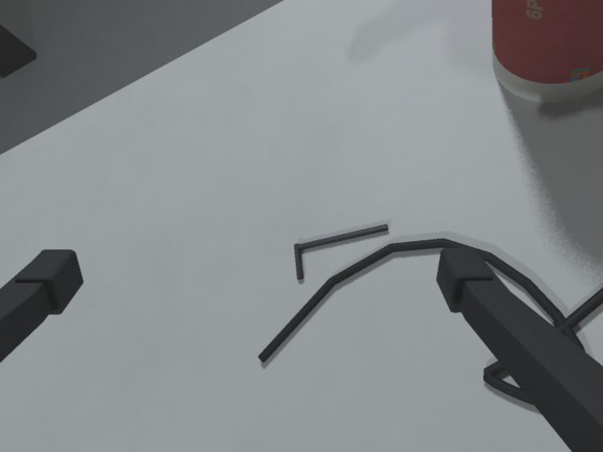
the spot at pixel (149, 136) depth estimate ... 32 cm
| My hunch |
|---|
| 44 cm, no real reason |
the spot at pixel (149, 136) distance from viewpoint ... 32 cm
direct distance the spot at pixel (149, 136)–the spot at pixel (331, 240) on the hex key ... 16 cm
